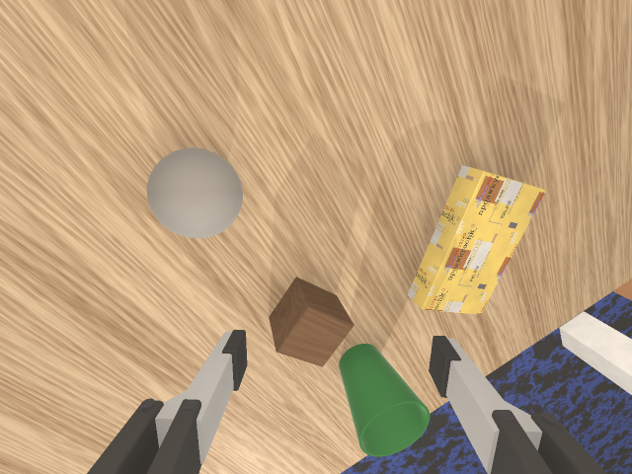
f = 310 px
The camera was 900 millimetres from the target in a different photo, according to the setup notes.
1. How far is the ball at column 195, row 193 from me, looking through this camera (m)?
approximately 0.211 metres
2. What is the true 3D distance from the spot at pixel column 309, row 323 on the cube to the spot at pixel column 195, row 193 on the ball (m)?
approximately 0.161 metres
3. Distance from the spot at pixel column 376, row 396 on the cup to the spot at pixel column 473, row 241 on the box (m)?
approximately 0.2 metres
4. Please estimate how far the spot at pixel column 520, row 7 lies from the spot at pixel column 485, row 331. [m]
approximately 0.406 metres
